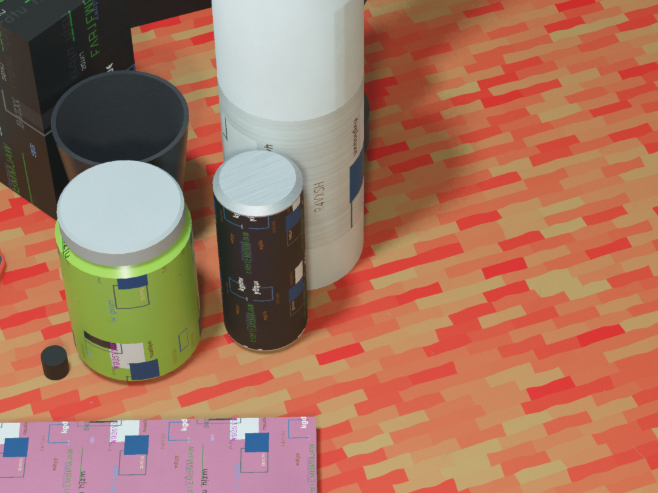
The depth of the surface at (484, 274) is 49.2 in.
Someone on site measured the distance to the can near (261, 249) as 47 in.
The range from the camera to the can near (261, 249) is 47 in.
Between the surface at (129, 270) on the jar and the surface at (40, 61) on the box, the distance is 6.4 in.
